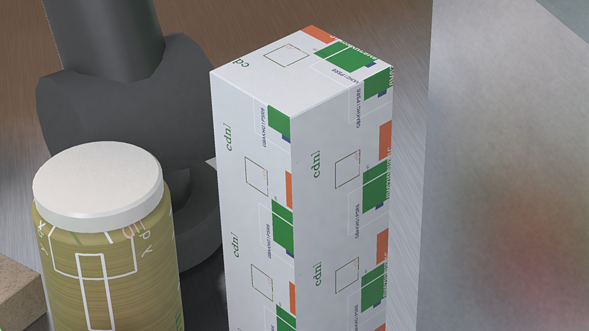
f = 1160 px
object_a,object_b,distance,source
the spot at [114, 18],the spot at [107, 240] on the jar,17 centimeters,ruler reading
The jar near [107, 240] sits 70.5 centimeters from the camera.
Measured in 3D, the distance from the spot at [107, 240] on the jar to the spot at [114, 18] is 17 centimeters.
